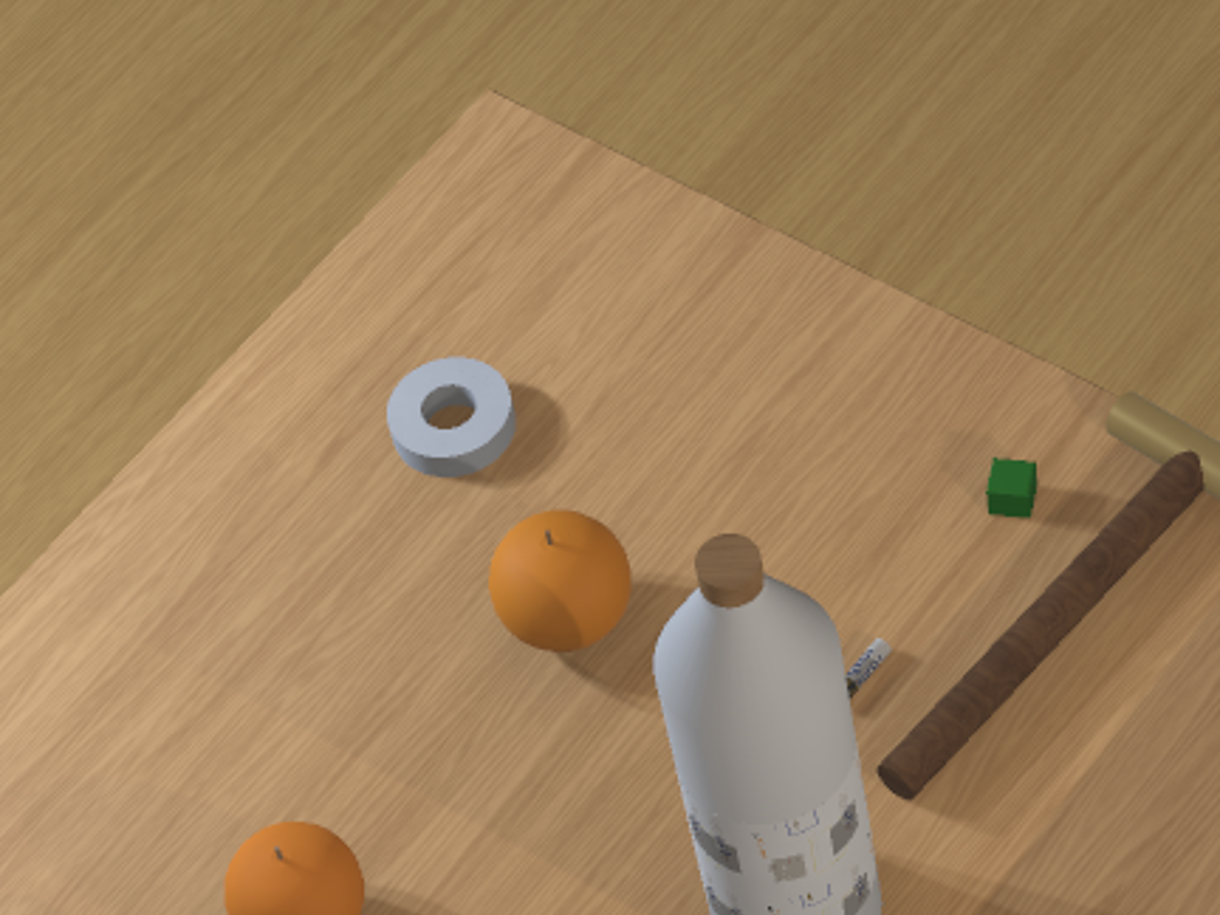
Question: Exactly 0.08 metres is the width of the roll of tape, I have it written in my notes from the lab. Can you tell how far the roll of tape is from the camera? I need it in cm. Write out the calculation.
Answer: Actual span ≈ 8.0 cm (as stated)
Edge pixels: (395, 436), (510, 398)
Span in the image = √((510 - 395)² + (436 - 398)²) = 121 px
Focal length ≈ 3770 px
Depth = focal length · actual span / span in the image = 3770 · 8.0 / 121 = 249.3 cm
